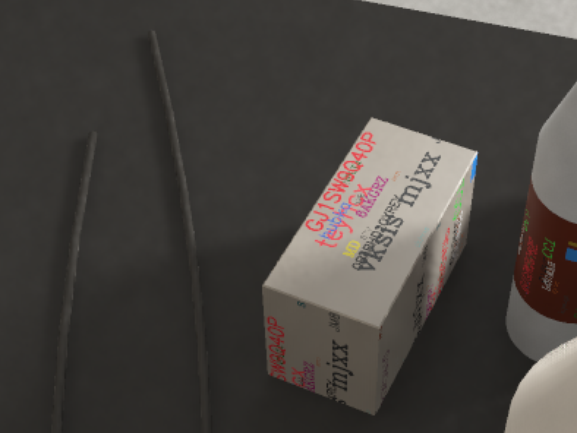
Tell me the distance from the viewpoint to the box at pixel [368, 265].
About 24.7 inches.

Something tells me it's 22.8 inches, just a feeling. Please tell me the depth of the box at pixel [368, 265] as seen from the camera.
About 24.7 inches.

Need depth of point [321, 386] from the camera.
About 26.1 inches.

